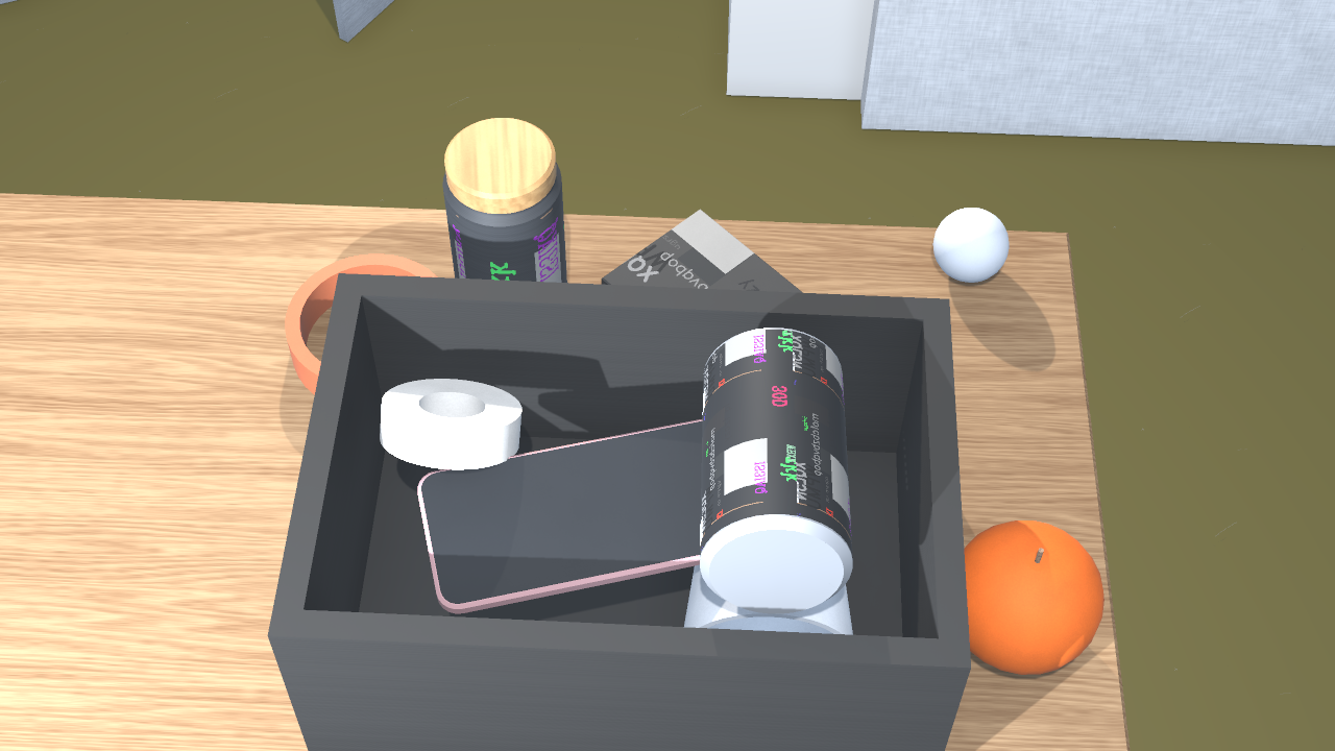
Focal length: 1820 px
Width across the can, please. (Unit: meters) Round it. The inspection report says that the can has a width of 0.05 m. 0.05 m
